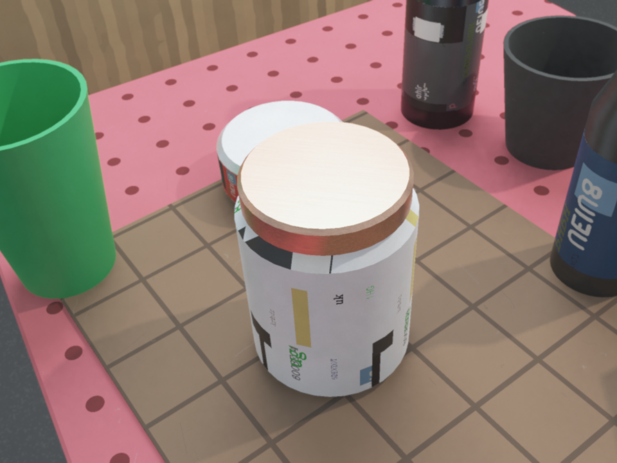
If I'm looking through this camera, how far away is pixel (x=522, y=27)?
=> 18.1in.
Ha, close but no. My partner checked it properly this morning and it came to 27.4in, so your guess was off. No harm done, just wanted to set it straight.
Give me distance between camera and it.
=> 27.4in.
